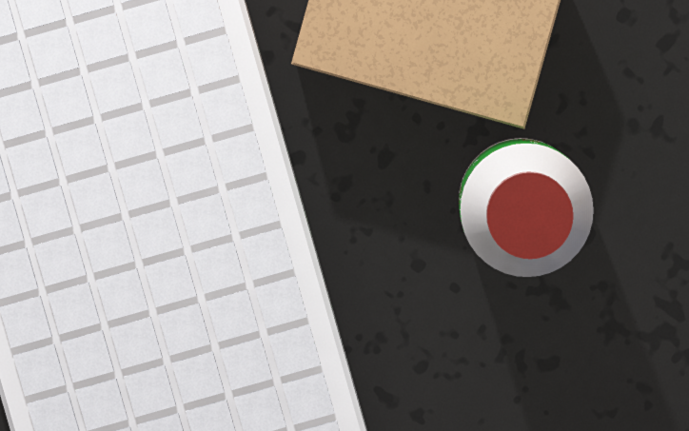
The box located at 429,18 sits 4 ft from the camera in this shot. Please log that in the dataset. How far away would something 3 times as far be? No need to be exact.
12 ft
